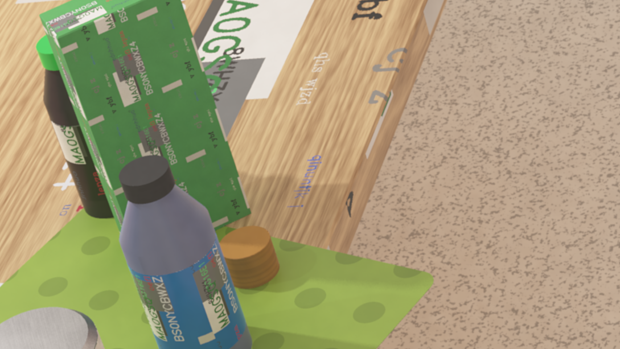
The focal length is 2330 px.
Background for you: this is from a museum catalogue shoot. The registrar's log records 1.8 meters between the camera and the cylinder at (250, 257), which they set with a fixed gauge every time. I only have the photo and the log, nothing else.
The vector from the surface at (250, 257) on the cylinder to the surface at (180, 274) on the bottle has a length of 0.13 meters.
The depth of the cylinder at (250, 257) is 1.8 meters.
